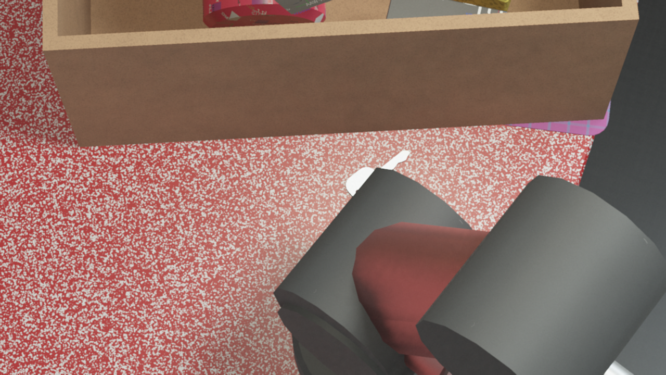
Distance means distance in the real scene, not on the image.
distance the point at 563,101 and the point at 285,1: 22.2 centimetres
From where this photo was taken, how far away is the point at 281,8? 125.3 centimetres
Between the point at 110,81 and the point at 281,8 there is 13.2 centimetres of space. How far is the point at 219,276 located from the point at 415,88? 19.3 centimetres
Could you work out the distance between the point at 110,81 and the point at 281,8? 13.2 centimetres
